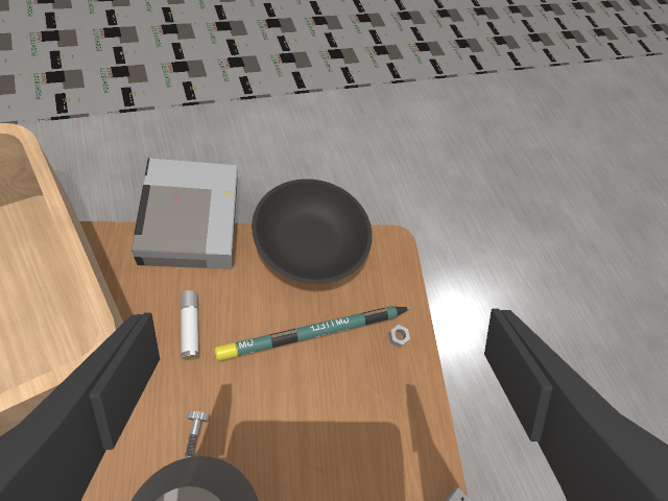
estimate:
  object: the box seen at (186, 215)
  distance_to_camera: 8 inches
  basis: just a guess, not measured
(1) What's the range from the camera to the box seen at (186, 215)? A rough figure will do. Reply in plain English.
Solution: The camera sees the box seen at (186, 215) at a depth of 13 inches.
